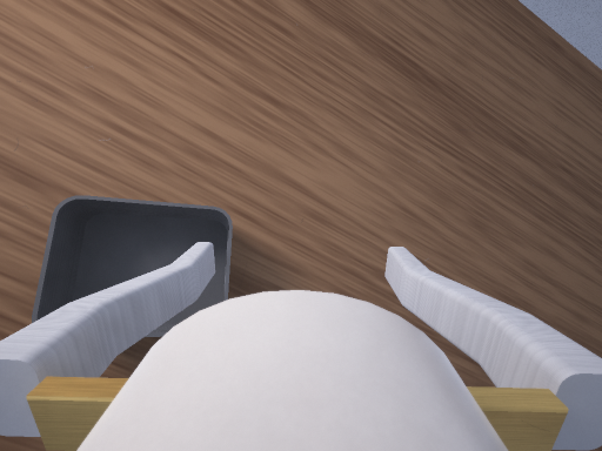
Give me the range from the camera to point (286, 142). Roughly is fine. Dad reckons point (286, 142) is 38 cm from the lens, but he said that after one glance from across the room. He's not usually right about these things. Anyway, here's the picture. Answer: 29 cm
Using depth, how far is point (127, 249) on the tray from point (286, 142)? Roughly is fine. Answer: 18 cm
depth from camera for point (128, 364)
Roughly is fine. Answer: 21 cm
